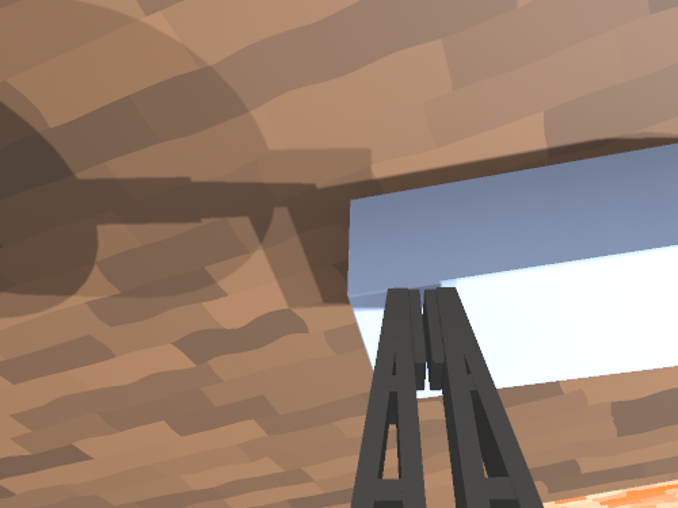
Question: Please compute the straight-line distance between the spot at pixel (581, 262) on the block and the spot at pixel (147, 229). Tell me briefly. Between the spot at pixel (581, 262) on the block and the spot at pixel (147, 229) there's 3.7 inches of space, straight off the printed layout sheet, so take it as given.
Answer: 3.7 inches, going by the figure you gave.

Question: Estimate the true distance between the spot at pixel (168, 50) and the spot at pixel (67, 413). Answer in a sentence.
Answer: I get 5.2 inches.

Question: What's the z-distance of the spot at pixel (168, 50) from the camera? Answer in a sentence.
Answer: It's 4.1 inches away.

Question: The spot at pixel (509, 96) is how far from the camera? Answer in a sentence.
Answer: The depth is 4.2 inches.

